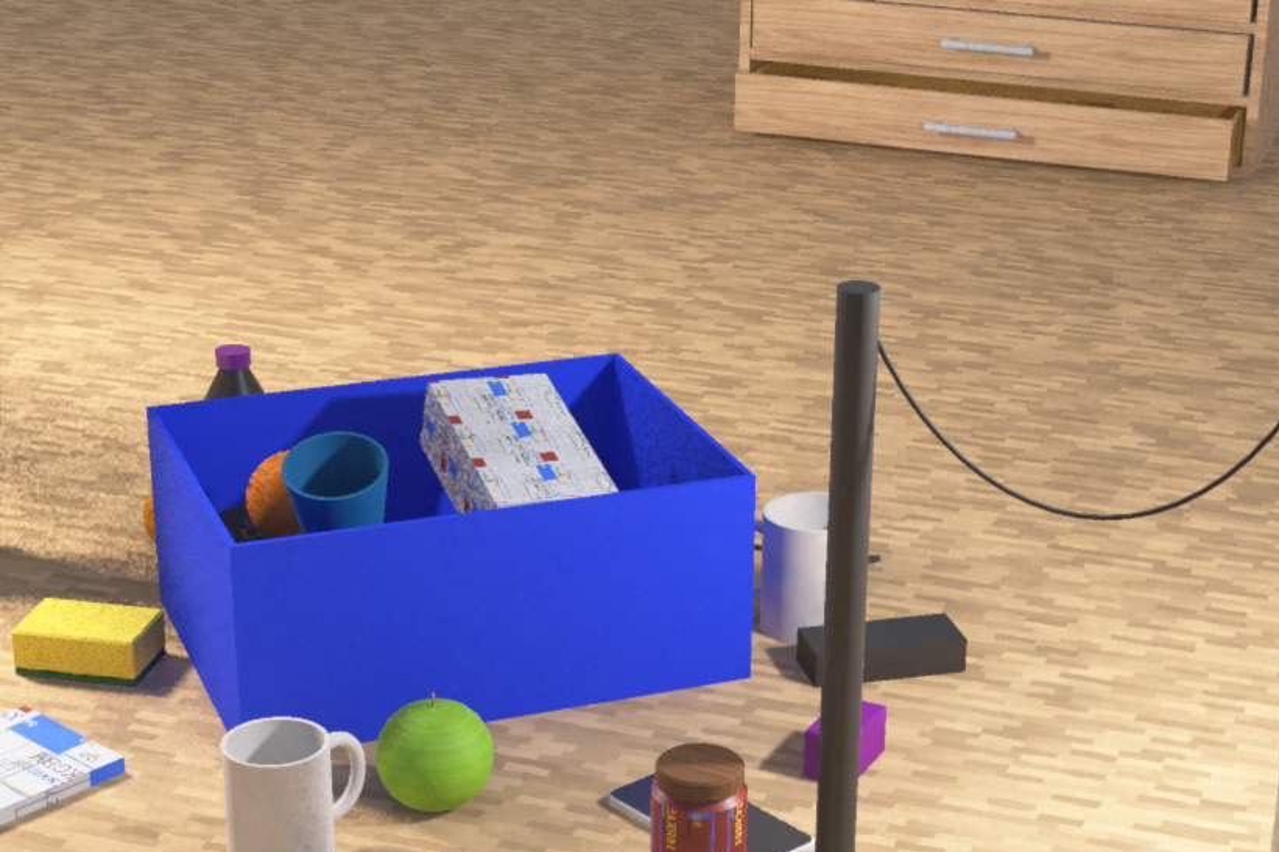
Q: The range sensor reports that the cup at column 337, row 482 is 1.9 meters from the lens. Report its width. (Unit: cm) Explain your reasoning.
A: Depth ≈ 190.0 cm (your figure)
Opposite edges: (286, 487), (387, 474)
Size in the image = √((387 − 286)² + (487 − 474)²) = 102 px
Focal length ≈ 2580 px
Physical size = depth × size in the image ÷ focal length = 190.0 × 102 ÷ 2580 = 7.5 cm
